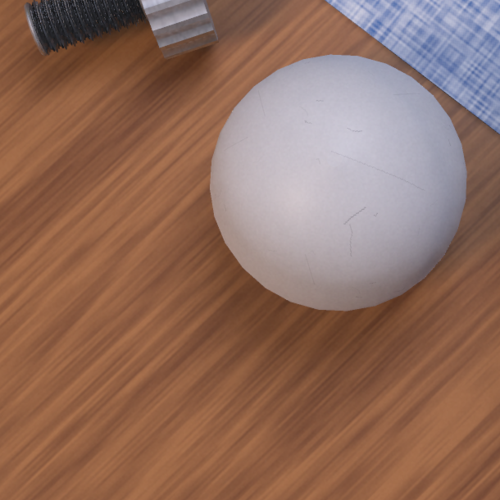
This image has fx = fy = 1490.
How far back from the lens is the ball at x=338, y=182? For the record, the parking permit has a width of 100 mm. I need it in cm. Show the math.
Physical size ~ 6.4 cm
Endpoints: (226, 122), (450, 242)
Apparent size = sqrt((450 - 226)**2 + (242 - 122)**2) = 254 px
Distance = focal length * physical size / apparent size = 1490 * 6.4 / 254 = 37.5 cm
